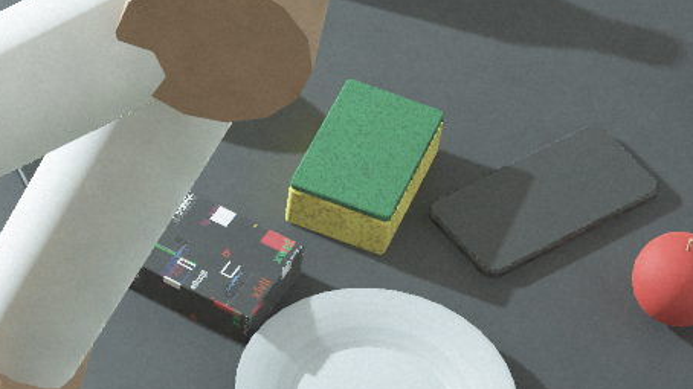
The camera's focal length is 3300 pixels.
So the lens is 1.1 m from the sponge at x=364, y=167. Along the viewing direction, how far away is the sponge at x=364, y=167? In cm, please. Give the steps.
Depth = 110.0 cm (your figure)
So the depth is 110.0 cm.
